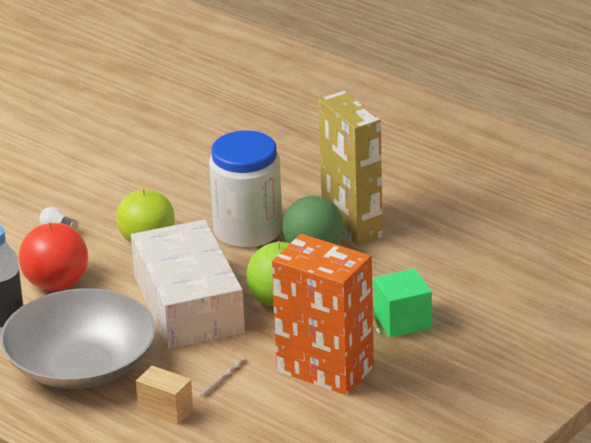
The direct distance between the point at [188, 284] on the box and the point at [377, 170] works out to 0.29 metres.
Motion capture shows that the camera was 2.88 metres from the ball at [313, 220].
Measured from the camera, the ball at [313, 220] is 2.88 metres away.
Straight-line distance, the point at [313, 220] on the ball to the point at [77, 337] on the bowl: 0.32 metres.
